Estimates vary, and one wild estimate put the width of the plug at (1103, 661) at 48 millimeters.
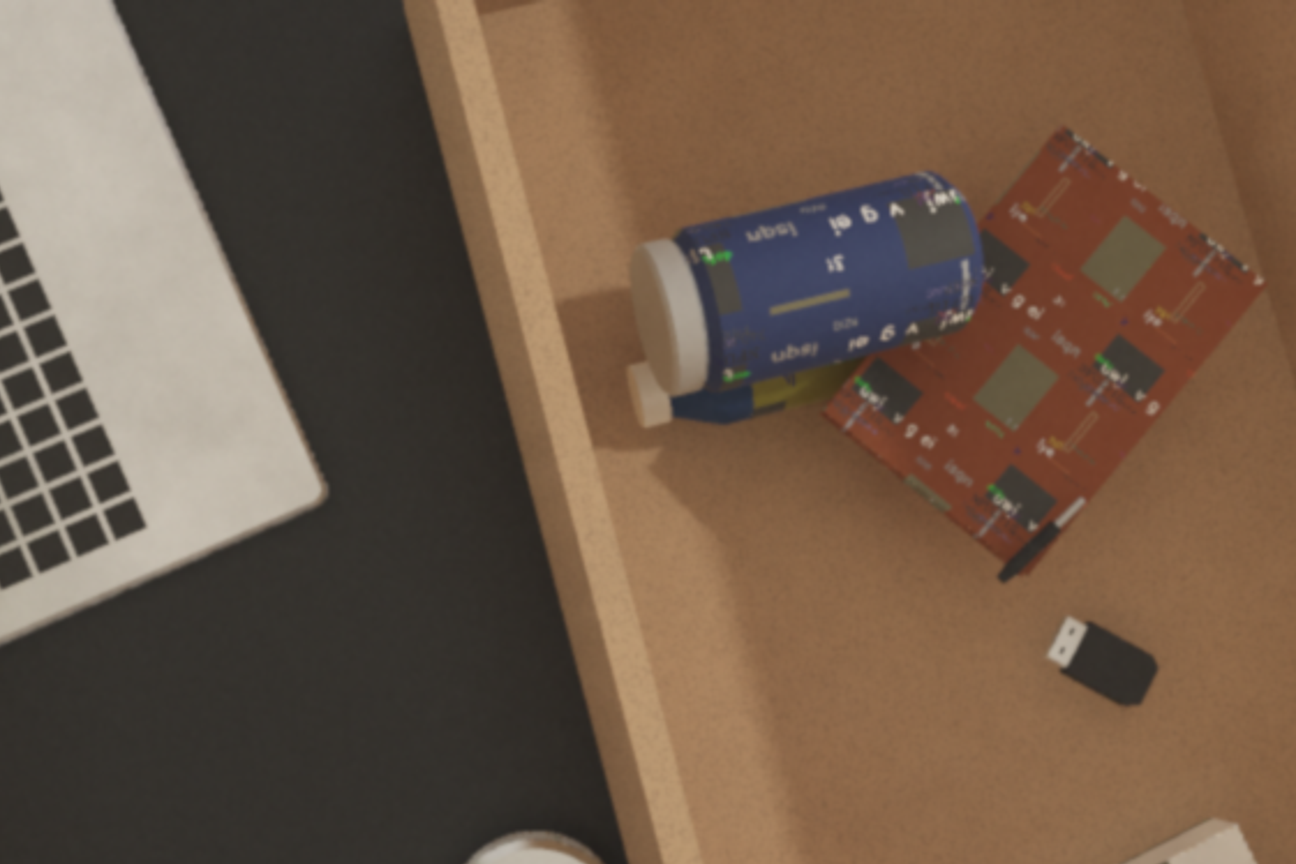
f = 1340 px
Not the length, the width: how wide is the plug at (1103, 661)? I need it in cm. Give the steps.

Distance ~ 65.3 cm
Endpoints: (1088, 686), (1115, 633)
Span in the image = sqrt((1115 - 1088)**2 + (686 - 633)**2) = 59 px
Actual span = distance * span in the image / focal length = 65.3 * 59 / 1340 = 2.9 cm
